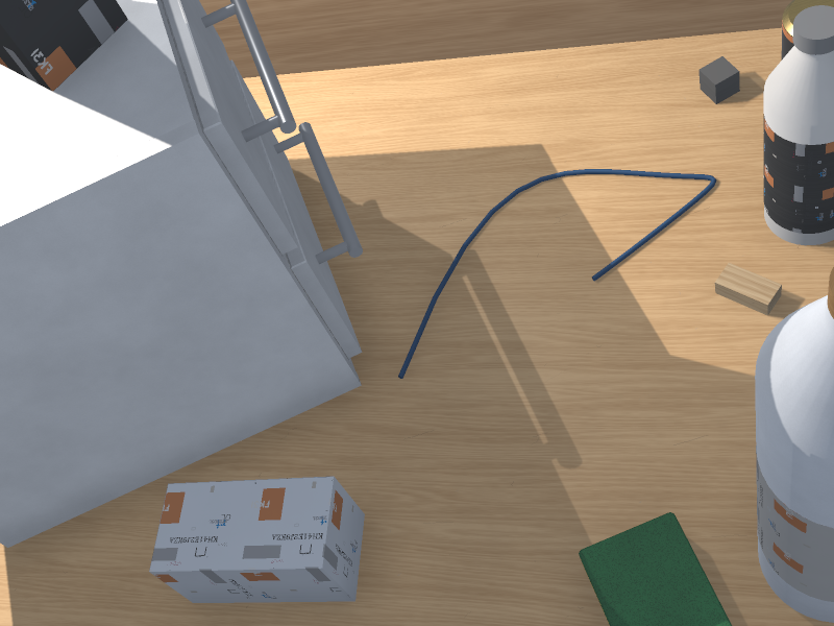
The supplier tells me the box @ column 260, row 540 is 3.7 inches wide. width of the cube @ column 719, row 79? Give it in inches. About 1.4 inches
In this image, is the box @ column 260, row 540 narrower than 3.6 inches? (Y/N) N
